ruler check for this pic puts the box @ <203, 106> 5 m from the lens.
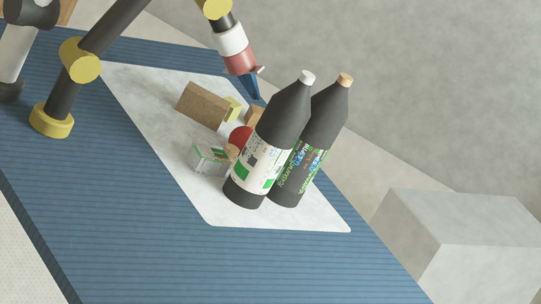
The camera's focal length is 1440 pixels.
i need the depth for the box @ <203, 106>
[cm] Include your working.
Distance = 500.0 cm (as stated)
Answer: 500.0 cm
